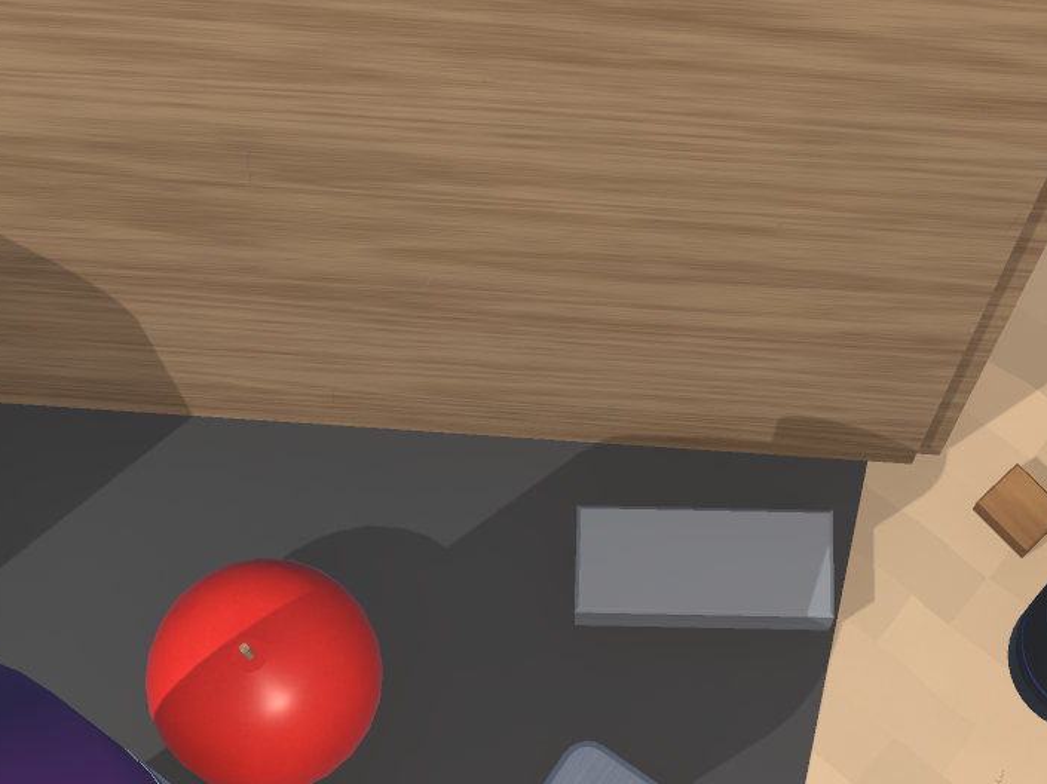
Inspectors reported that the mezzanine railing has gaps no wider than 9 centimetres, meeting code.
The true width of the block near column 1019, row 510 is 2 centimetres.
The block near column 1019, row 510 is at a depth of 70 centimetres.
